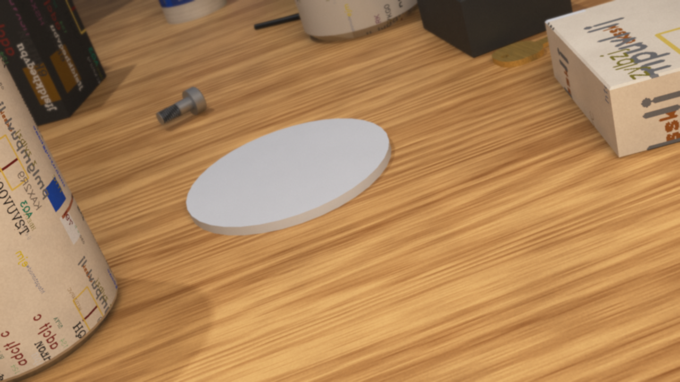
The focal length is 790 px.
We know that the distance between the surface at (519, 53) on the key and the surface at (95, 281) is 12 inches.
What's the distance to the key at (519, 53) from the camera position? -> 20.3 inches
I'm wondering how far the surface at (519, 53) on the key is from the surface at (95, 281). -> 12 inches
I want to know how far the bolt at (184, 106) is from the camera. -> 23.6 inches
